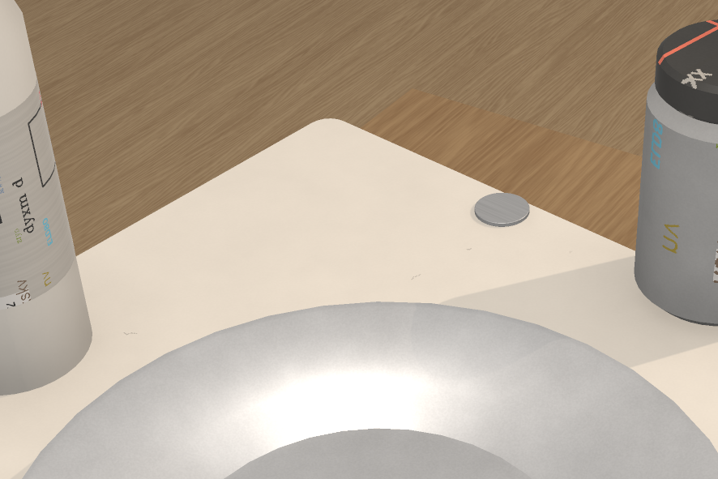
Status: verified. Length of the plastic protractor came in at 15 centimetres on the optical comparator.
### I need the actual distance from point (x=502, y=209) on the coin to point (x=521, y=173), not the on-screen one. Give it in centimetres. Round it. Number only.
3

